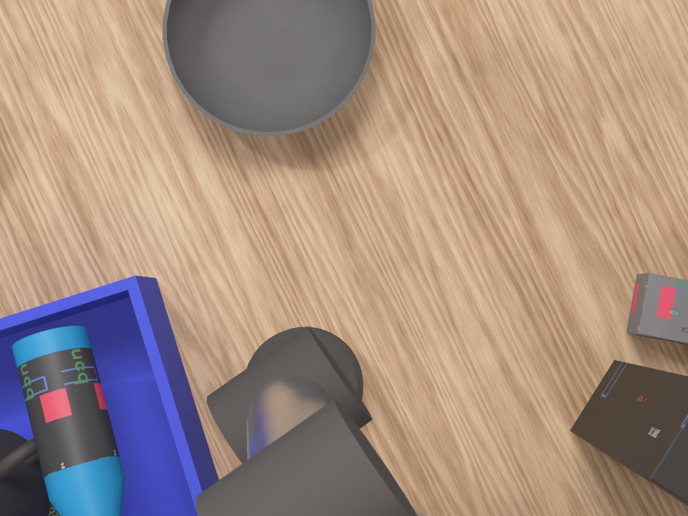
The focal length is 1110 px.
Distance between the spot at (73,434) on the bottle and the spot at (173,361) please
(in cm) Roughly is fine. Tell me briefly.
About 10 cm, straight-line.

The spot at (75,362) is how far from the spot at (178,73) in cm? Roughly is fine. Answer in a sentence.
That's roughly 21 cm.

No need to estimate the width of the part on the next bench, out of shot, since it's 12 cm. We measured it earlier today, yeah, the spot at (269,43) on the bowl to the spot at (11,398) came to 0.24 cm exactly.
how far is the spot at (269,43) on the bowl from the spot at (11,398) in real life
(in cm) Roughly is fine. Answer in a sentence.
About 32 cm, going by the photo. Is 0.24 cm a typo?

